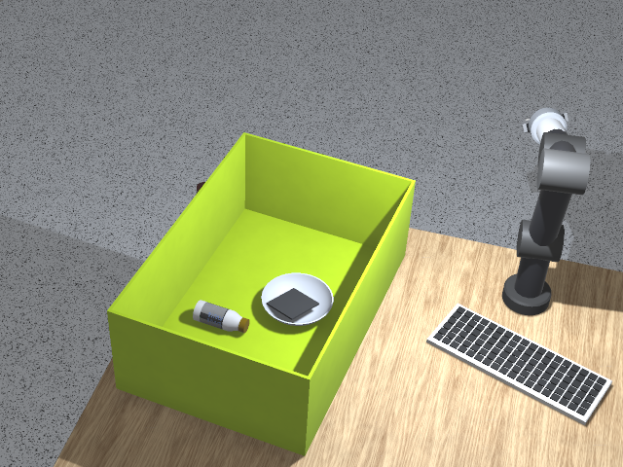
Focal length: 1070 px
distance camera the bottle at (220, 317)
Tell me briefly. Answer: About 7.2 feet.
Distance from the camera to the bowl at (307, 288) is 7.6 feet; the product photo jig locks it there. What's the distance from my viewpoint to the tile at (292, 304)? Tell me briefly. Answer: The depth is 7.4 feet.
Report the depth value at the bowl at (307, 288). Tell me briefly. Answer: The depth is 7.6 feet.
